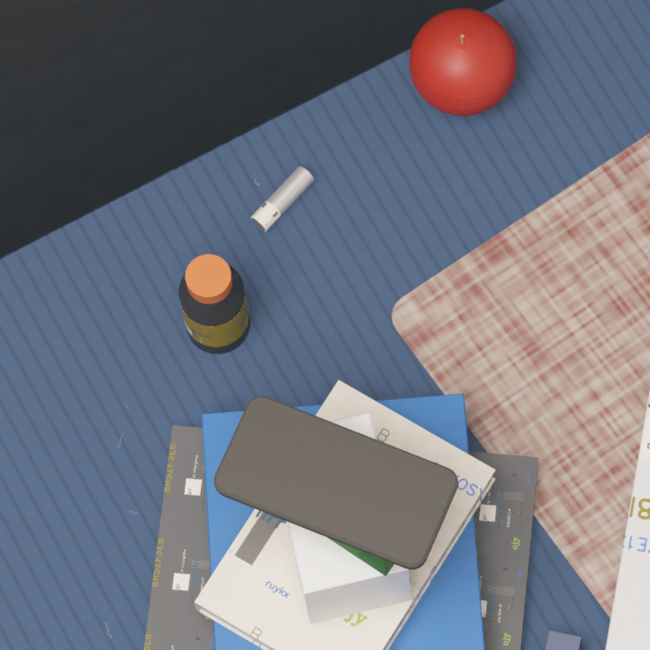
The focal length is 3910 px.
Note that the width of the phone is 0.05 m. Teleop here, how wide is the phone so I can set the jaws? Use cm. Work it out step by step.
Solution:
Physical size = 5.0 cm (from the question)
So the width is 5.0 cm.
